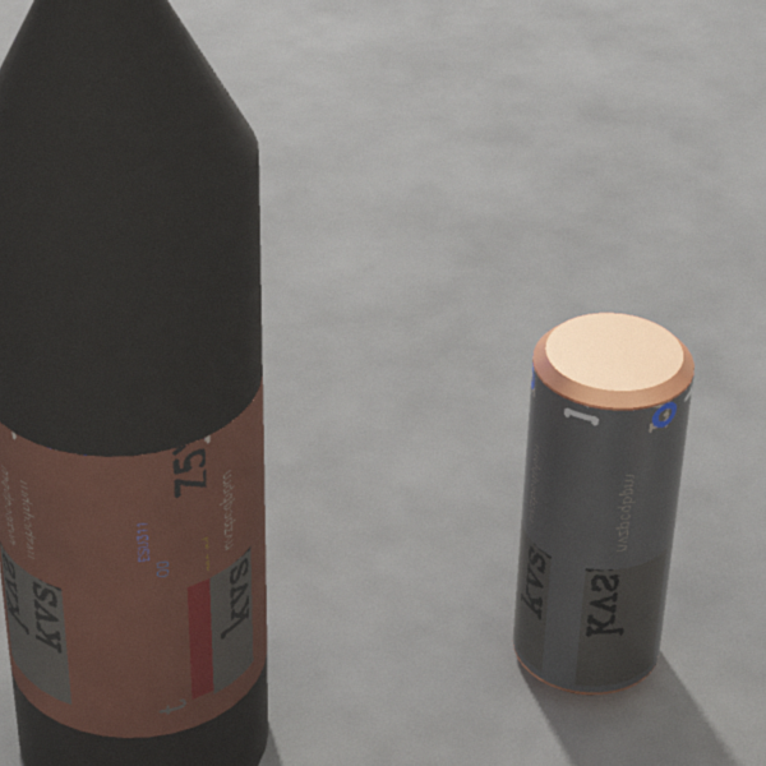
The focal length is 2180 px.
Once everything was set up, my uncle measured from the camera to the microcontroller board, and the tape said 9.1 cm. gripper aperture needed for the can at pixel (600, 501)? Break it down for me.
Distance ≈ 74.4 cm
Endpoints: (522, 497), (676, 510)
Apparent size = sqrt((676 - 522)^2 + (510 - 497)^2) = 155 px
Real size = distance * apparent size / focal length = 74.4 * 155 / 2180 = 5.3 cm
